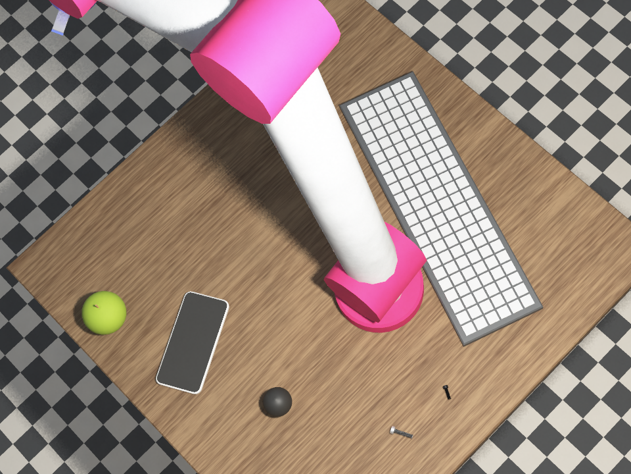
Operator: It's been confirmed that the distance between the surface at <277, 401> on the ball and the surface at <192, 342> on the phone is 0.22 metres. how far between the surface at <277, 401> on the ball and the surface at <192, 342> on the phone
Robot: 0.22 metres
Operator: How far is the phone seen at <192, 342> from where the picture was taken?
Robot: 2.19 metres
